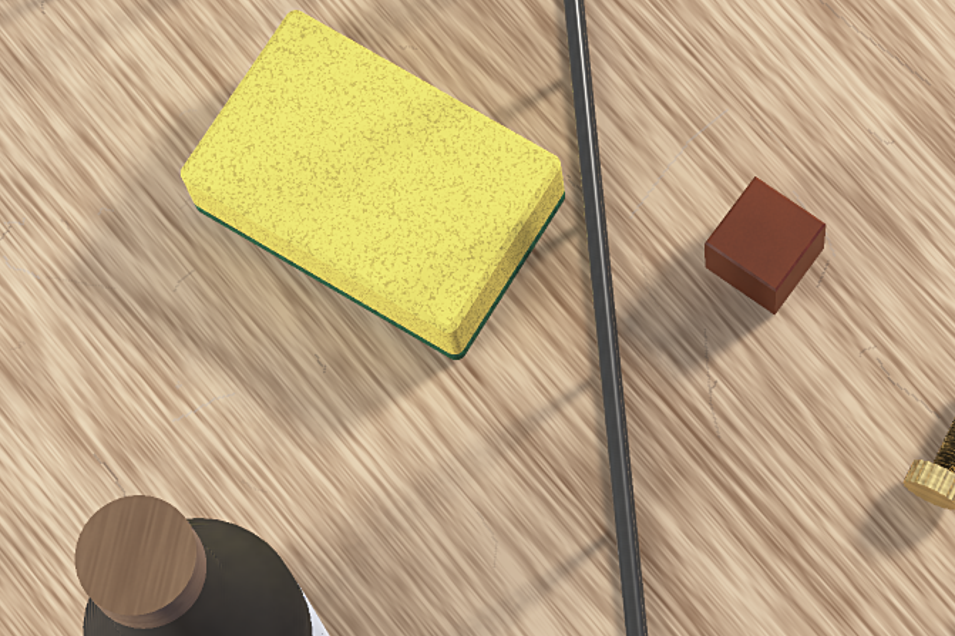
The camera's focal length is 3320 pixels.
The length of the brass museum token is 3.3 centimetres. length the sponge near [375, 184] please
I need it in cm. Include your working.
Depth ≈ 106.2 cm
Endpoints: (231, 98), (520, 267)
Apparent span = √((520 - 231)² + (267 - 98)²) = 335 px
True span = depth · apparent span / focal length = 106.2 · 335 / 3320 = 10.7 cm
